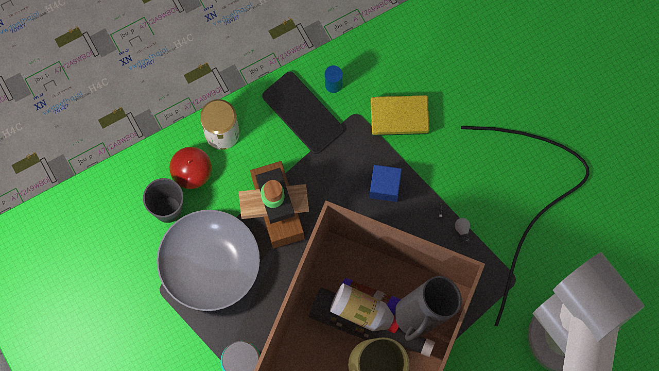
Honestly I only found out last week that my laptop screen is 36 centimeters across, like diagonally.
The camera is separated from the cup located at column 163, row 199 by 351 centimeters.
